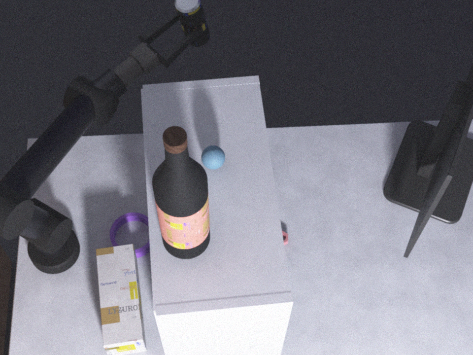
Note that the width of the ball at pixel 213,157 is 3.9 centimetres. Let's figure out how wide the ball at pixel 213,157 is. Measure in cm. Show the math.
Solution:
True size ≈ 3.9 cm (given)
There's nothing to calculate: the width is 3.9 cm.
